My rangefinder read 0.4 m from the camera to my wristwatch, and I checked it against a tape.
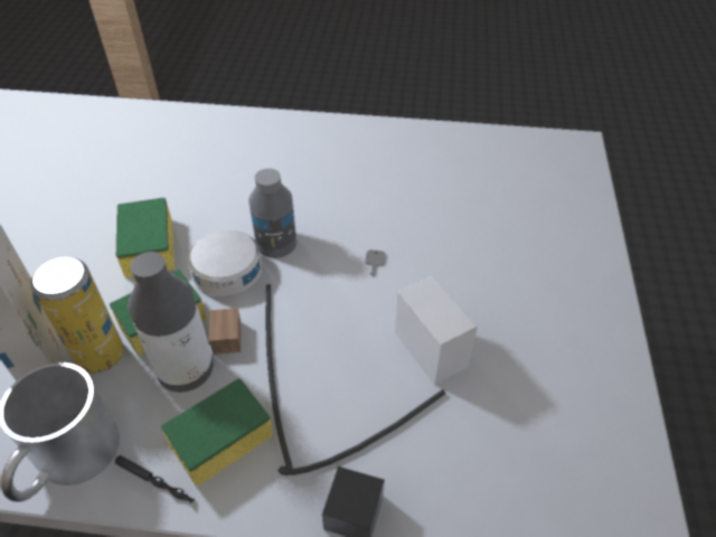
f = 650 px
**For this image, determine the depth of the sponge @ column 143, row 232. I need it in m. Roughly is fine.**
about 0.78 m

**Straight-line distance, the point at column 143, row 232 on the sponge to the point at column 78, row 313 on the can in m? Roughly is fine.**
about 0.18 m

